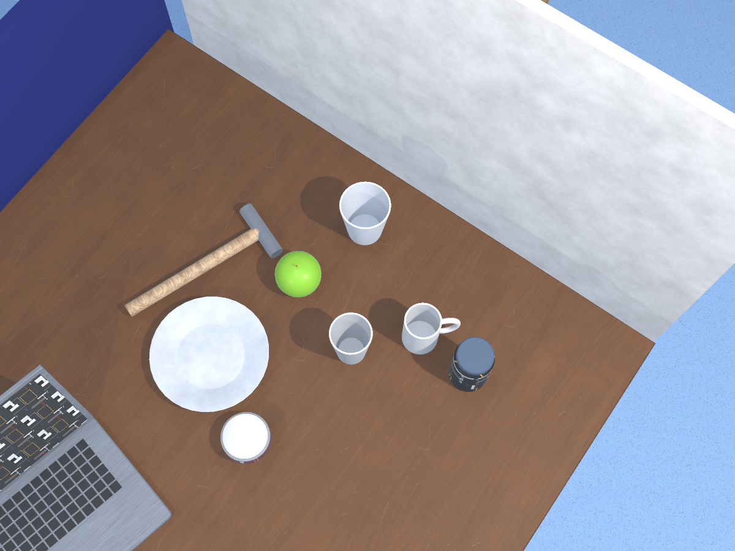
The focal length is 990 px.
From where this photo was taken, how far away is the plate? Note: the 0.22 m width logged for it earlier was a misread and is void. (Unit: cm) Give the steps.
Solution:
Real span ≈ 21.0 cm
Opposite edges: (149, 354), (268, 354)
Apparent span = 268 - 149 = 119 px
Depth = focal length · real span / apparent span = 990 · 21.0 / 119 = 174.7 cm
